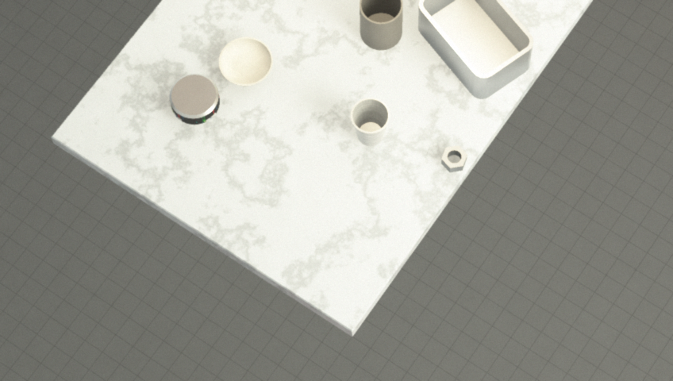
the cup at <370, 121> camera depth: 3.2 m
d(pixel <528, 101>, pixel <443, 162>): 1.1 m
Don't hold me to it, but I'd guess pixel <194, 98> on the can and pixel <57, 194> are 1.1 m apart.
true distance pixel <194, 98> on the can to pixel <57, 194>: 1 m
